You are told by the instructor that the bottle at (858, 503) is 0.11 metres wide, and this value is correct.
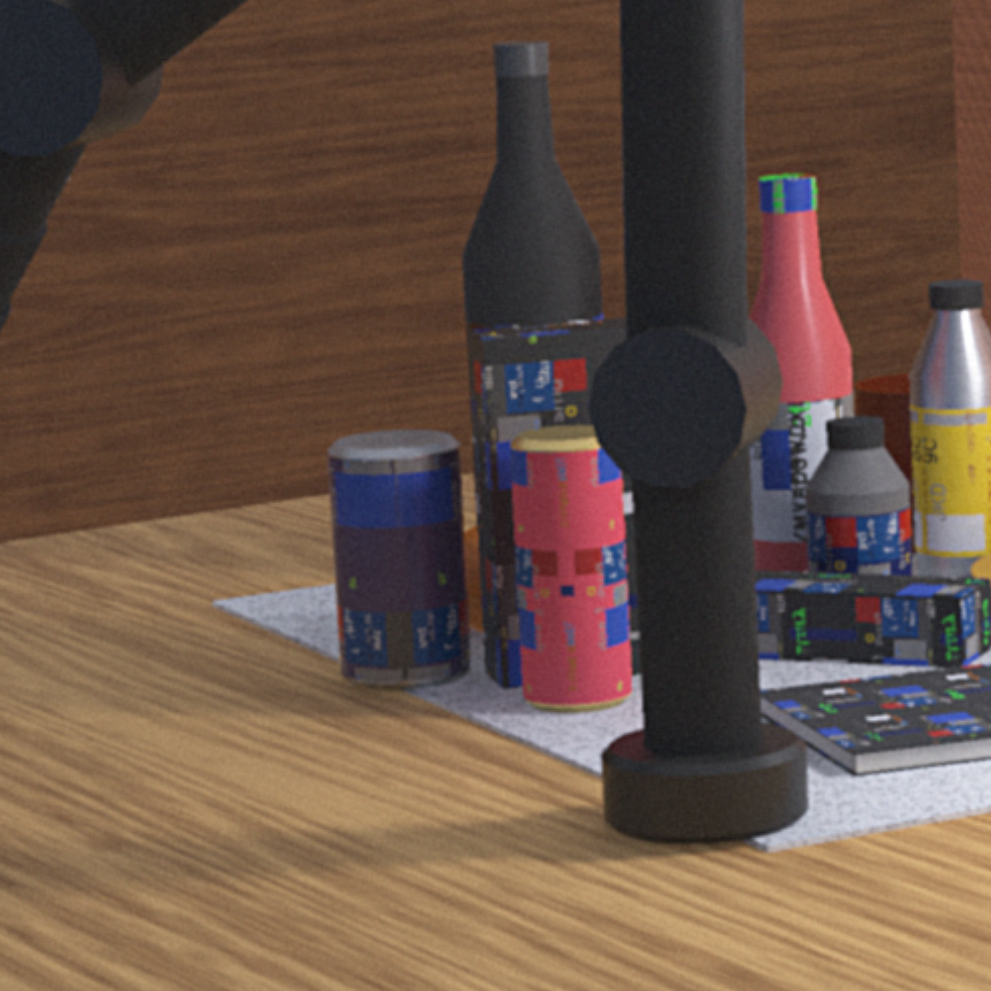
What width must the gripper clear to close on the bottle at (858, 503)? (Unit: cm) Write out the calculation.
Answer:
True size ≈ 11.0 cm (your figure)
So the width is 11.0 cm.
